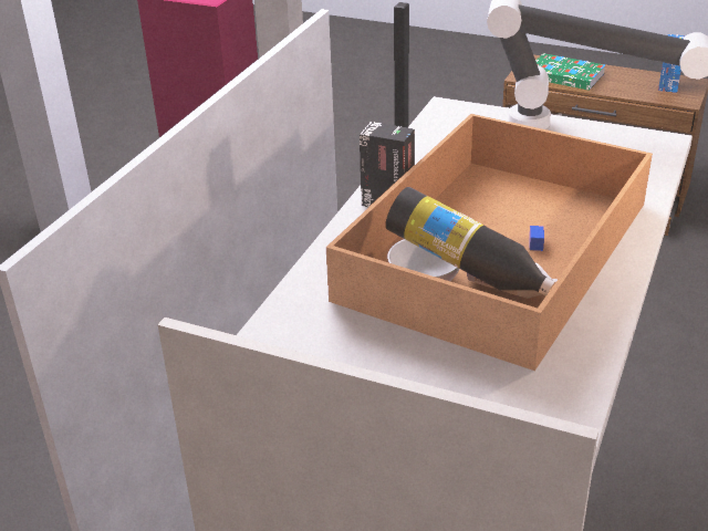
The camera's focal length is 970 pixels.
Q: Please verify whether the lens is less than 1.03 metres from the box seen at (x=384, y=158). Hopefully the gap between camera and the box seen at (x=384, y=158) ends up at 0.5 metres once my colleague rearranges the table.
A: No
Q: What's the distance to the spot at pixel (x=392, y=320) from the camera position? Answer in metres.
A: About 1.7 metres
